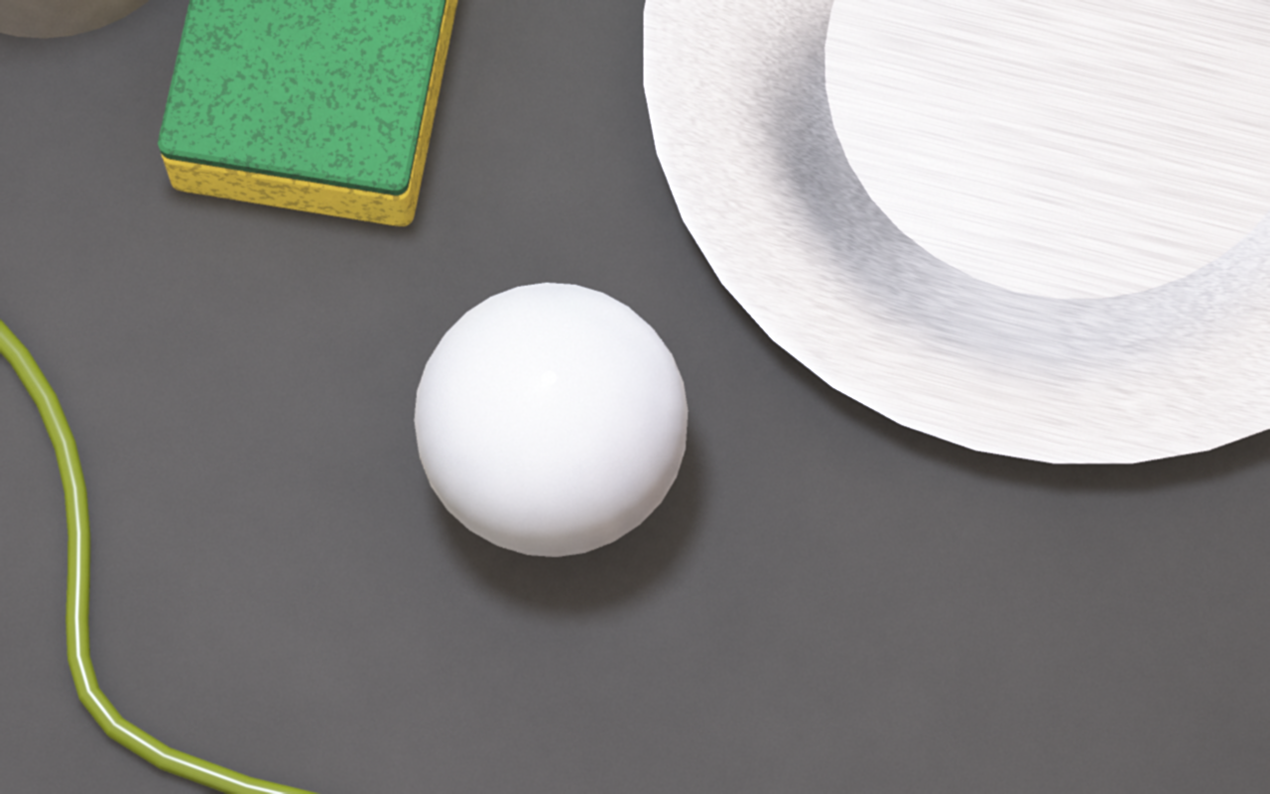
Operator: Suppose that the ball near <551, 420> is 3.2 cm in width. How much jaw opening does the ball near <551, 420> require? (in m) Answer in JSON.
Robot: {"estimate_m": 0.032}
